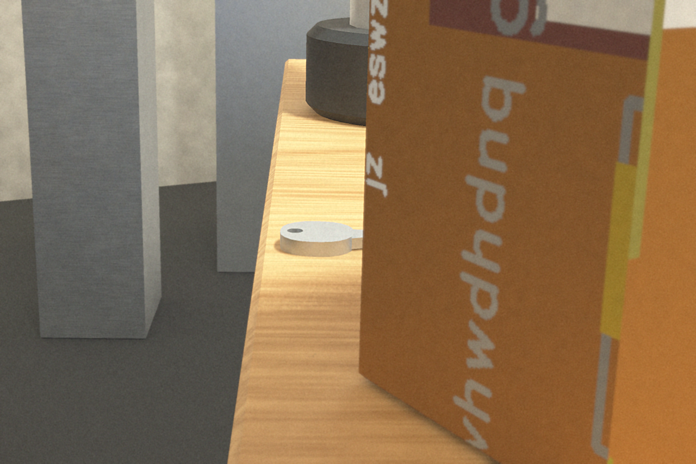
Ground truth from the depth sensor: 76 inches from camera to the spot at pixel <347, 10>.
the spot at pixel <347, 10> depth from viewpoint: 76 inches.
